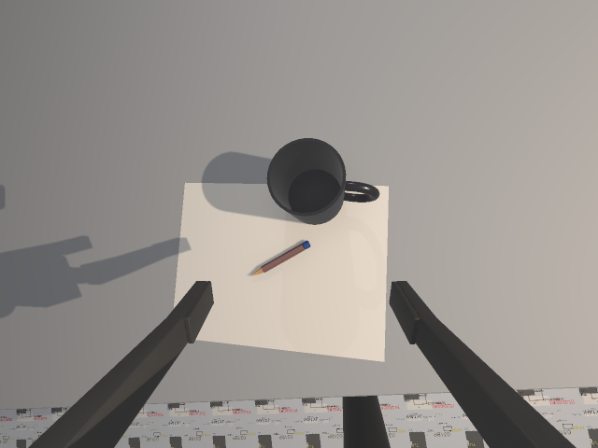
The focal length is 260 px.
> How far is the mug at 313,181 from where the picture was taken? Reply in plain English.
The z-distance from the camera to the mug at 313,181 is 34.1 centimeters.
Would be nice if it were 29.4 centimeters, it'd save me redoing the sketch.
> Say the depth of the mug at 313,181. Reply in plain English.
Measured from the camera, the mug at 313,181 is 34.1 centimeters away.
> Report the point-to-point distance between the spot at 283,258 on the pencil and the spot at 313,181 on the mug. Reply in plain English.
Measured point to point, the spot at 283,258 on the pencil and the spot at 313,181 on the mug are 10.6 centimeters apart.
